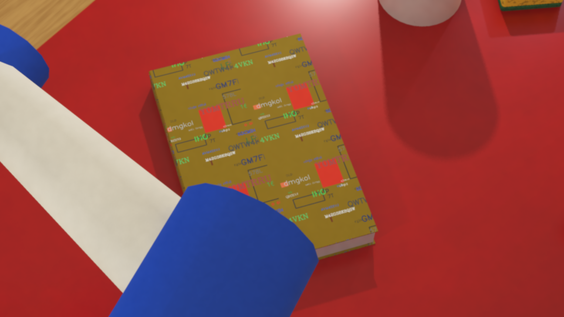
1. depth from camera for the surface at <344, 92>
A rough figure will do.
0.95 m
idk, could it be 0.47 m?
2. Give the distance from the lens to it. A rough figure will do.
0.95 m
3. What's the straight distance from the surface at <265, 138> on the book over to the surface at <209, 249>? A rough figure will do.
0.52 m
